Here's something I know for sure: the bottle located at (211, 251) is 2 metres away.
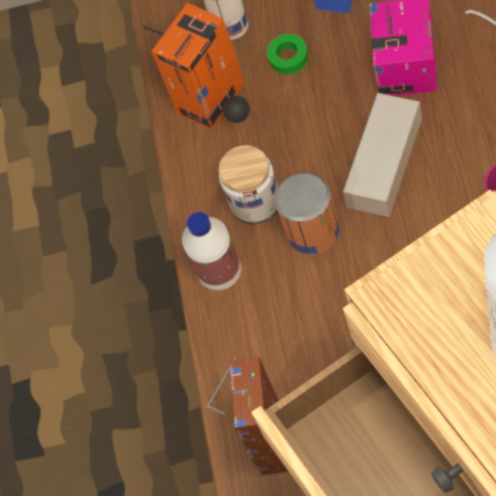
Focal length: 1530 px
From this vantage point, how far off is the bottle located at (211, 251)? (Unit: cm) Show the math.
Distance from the camera = 200.0 cm (your figure)
There's nothing to calculate: the depth is 200.0 cm.
